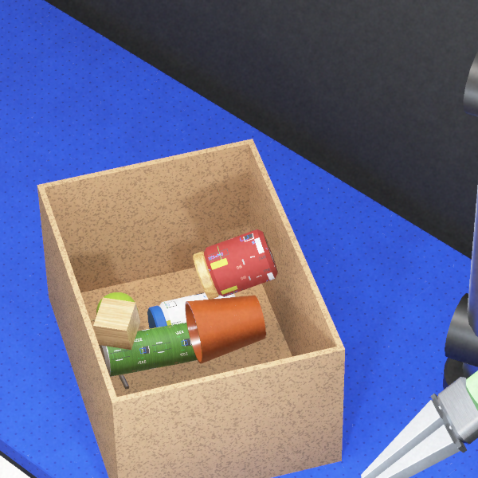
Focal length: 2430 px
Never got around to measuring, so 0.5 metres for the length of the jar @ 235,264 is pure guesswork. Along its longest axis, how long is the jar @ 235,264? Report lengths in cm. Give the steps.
Distance from the camera ≈ 312.9 cm
Edges: (199, 278), (271, 252)
Size in pixels = sqrt((271 - 199)^2 + (278 - 252)^2) = 77 px
Physical size = distance from the camera * size in pixels / focal length = 312.9 * 77 / 2430 = 9.9 cm
